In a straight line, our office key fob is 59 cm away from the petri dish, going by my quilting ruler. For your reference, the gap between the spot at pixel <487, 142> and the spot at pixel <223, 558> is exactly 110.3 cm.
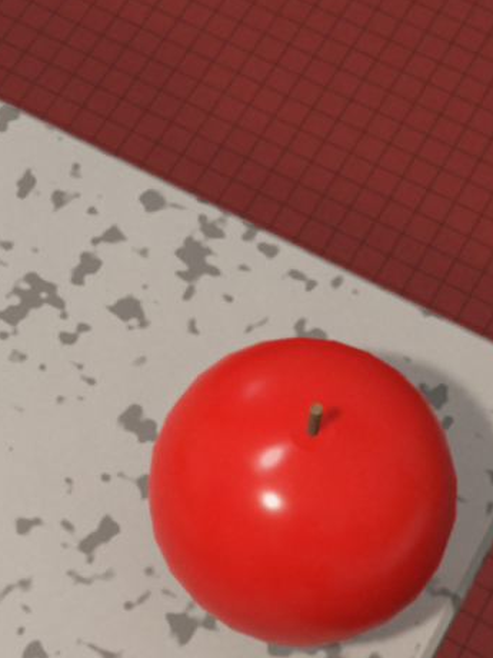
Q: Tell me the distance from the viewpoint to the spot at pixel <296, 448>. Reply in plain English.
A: 31.3 cm from the camera.
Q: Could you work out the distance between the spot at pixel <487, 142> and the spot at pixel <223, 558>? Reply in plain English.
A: 110.3 cm
